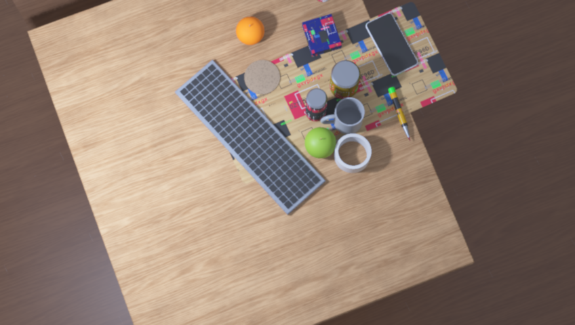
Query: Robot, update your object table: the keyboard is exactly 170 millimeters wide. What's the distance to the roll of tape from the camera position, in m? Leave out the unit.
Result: 4.28
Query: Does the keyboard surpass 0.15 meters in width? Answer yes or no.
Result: Yes
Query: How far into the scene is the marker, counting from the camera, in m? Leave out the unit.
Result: 4.31
